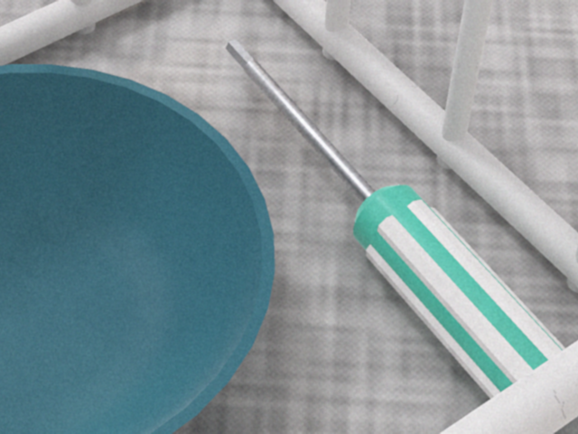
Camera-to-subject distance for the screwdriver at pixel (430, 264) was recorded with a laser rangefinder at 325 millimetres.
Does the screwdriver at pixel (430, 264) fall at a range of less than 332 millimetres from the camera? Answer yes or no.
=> Yes
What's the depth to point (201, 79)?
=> 386 millimetres.
